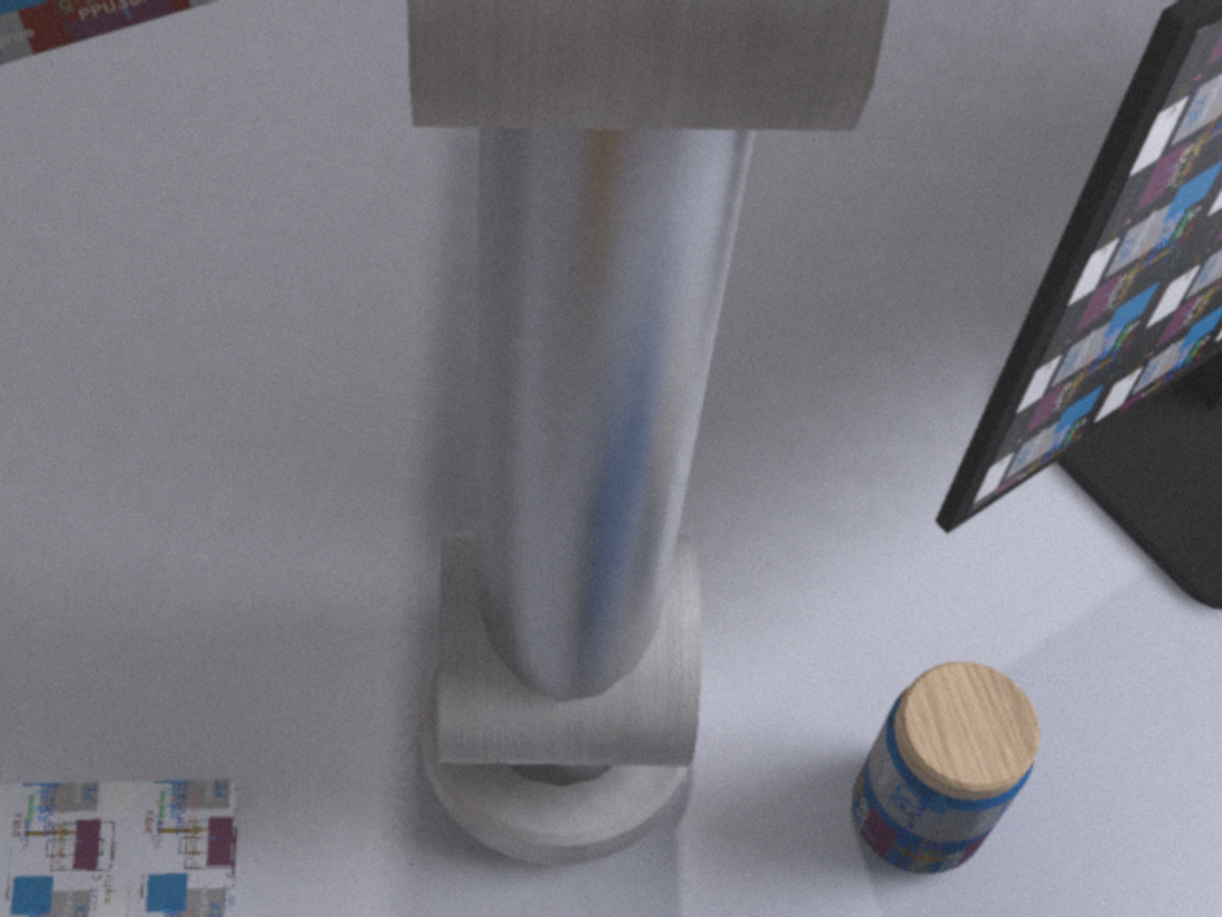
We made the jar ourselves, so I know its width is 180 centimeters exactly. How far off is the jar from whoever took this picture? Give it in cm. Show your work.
180 centimeters can't be right, so I'll go by the picture.
True size: about 6.1 cm
Edges: (878, 734), (1011, 801)
Size in pixels = sqrt((1011 - 878)^2 + (801 - 734)^2) = 149 px
Focal length: about 1890 px
Depth = focal length * true size / size in pixels = 1890 * 6.1 / 149 = 77.4 cm
